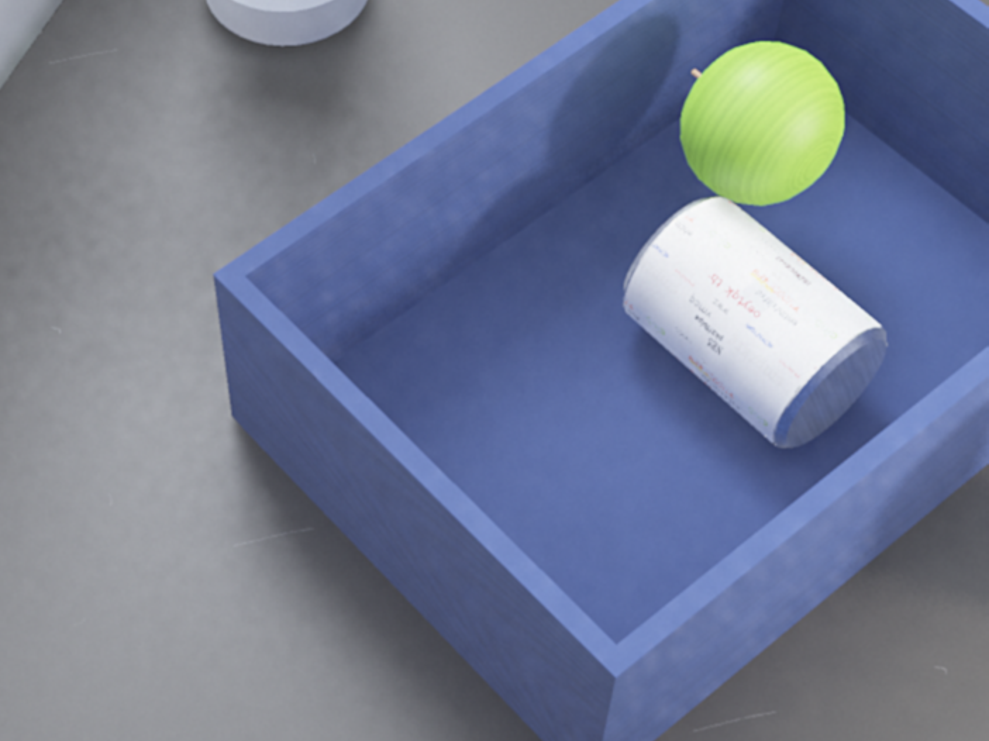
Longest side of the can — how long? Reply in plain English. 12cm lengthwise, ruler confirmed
I'll go with the given 12cm.

